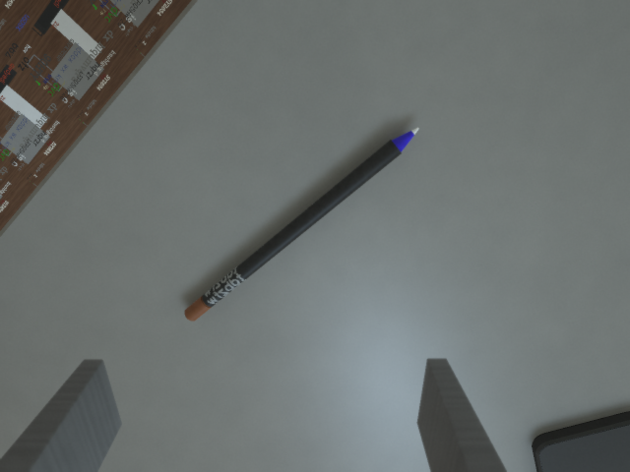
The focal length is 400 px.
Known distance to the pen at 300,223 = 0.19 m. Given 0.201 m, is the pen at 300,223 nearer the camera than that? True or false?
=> true
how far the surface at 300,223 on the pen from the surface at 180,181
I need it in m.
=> 0.06
